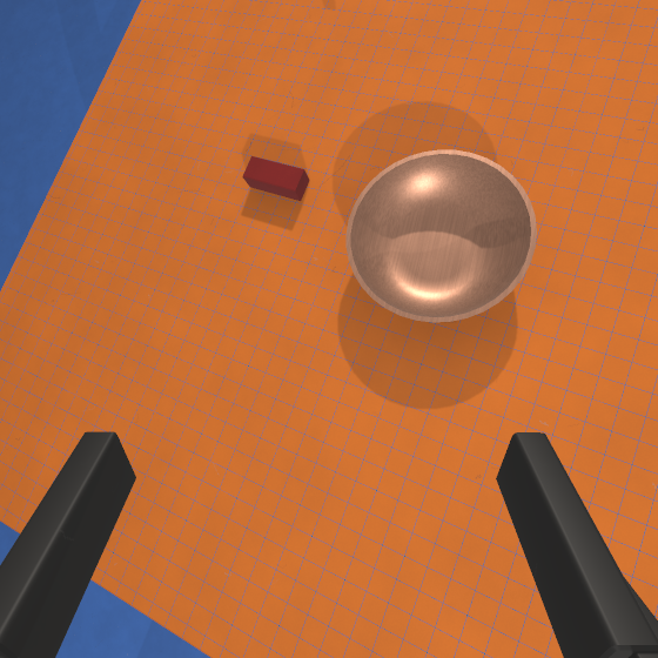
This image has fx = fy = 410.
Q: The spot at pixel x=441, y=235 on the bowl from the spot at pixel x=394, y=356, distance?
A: 8.7 centimetres.
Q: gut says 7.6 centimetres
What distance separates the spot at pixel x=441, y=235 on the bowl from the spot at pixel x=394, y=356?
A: 8.7 centimetres.
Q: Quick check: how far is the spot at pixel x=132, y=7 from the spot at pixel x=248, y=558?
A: 192.5 centimetres.
